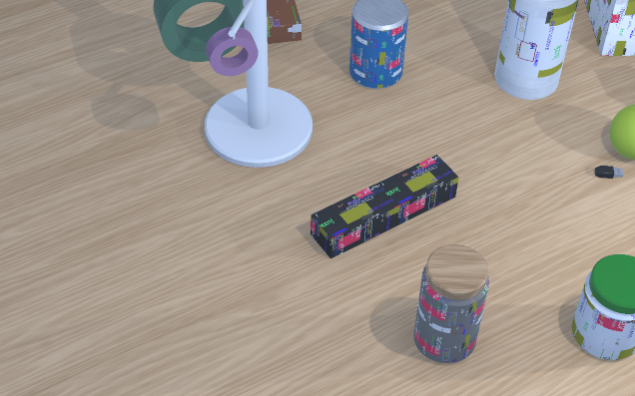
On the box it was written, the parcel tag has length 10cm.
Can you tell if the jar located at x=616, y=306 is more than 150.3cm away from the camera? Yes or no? no
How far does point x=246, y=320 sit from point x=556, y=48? That's roughly 55.1cm.
